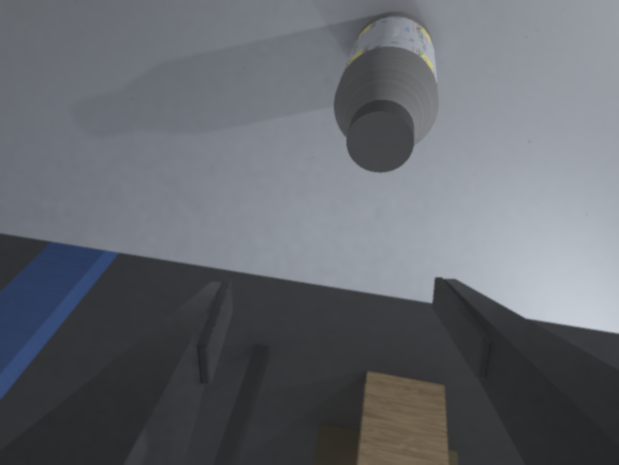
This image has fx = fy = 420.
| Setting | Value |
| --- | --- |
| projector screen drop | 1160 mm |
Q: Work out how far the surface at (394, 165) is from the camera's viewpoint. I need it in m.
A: The distance from the camera to the surface at (394, 165) is 0.194m.
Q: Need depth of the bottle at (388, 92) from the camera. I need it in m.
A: The bottle at (388, 92) sits 0.193m from the camera.
